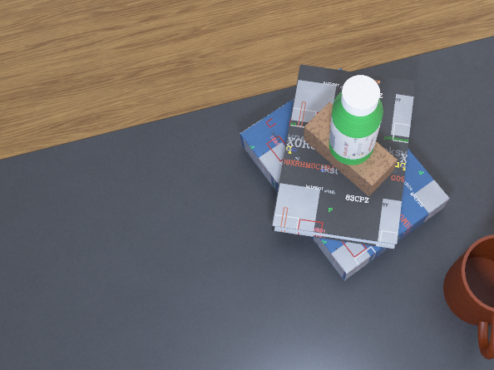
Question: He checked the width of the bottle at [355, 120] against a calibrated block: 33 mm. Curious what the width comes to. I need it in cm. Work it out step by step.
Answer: True span = 3.3 cm (given)
No estimate is needed, so the answer is 3.3 cm.
